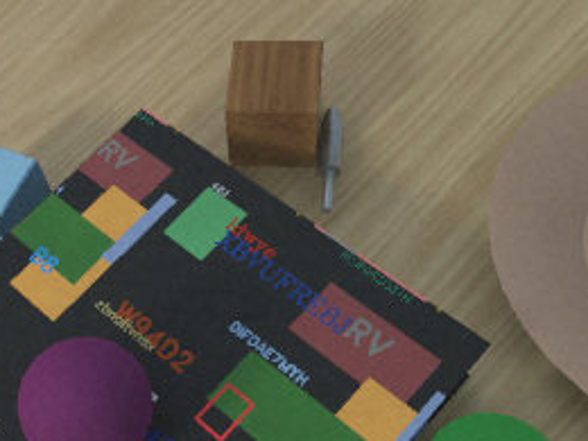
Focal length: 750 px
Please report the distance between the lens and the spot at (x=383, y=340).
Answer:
around 0.243 metres
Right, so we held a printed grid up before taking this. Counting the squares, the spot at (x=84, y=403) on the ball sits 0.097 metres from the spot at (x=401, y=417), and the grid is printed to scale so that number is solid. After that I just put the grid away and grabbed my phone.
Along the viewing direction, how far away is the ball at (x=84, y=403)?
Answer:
around 0.191 metres
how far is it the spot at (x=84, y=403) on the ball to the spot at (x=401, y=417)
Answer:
0.097 metres
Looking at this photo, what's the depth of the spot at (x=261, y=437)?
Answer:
around 0.226 metres
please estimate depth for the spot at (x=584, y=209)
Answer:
around 0.3 metres
